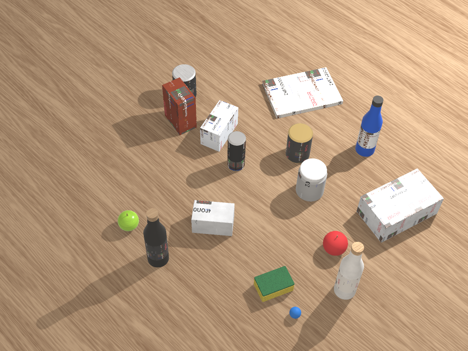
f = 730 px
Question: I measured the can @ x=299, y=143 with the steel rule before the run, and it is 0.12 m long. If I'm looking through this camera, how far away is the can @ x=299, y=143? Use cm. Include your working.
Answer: Real size ≈ 12.0 cm (given)
Opposite edges: (296, 163), (301, 123)
Size in the image = sqrt((301 - 296)^2 + (163 - 123)^2) = 40 px
Depth = focal length * real size / size in the image = 730 * 12.0 / 40 = 219.0 cm
